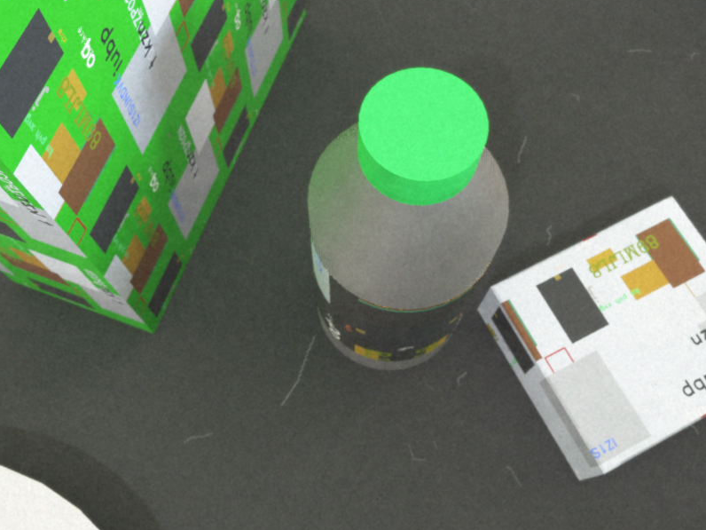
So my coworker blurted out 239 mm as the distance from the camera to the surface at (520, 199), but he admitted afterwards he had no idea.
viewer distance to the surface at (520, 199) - 316 mm
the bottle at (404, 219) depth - 187 mm
